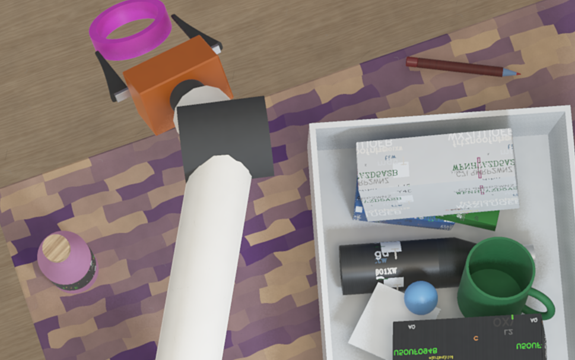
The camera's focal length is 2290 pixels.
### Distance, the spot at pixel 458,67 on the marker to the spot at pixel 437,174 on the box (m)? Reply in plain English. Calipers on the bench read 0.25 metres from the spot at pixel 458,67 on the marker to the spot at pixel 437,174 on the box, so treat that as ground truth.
The 3D distance between the spot at pixel 458,67 on the marker and the spot at pixel 437,174 on the box comes to 0.25 metres.

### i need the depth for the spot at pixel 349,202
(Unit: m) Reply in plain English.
Relative to the camera, the spot at pixel 349,202 sits at a depth of 2.77 metres.

